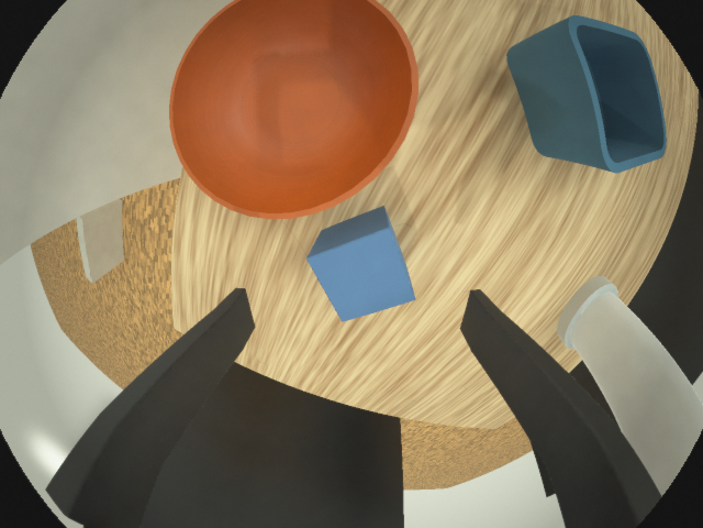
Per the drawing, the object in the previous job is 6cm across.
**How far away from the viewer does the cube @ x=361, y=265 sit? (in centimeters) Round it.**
12

